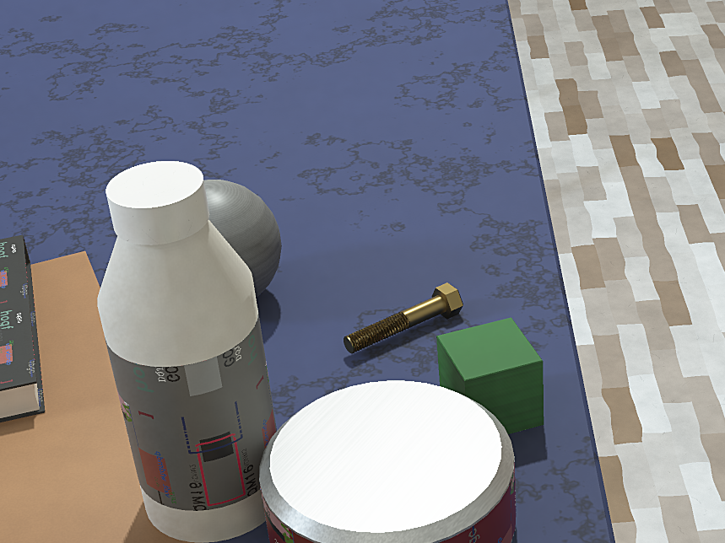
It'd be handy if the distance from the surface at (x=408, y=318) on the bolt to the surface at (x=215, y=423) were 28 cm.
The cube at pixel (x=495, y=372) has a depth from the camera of 48 cm.
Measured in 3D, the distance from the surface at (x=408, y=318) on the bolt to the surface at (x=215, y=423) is 13.7 cm.
